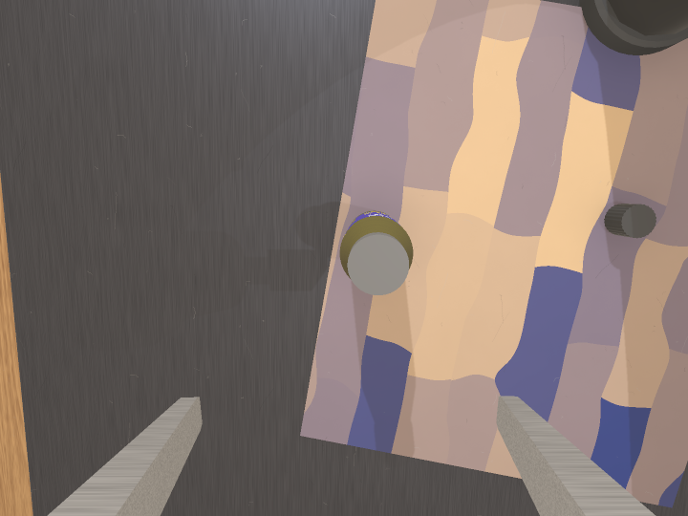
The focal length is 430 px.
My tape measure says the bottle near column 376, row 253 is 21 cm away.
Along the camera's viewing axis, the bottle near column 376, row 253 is 21 cm out.
